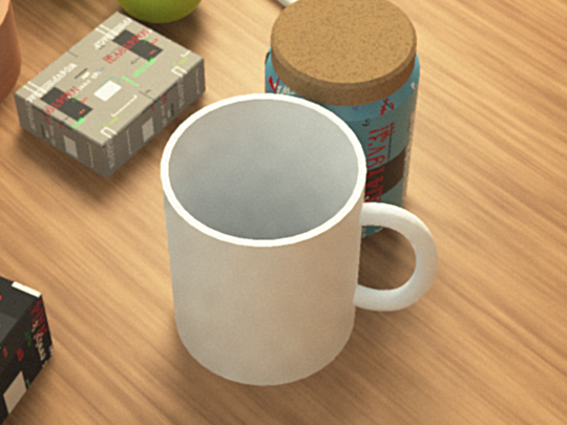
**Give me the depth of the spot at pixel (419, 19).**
81.1 cm

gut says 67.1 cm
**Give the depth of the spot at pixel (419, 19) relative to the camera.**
81.1 cm

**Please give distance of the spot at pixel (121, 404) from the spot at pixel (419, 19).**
31.5 cm

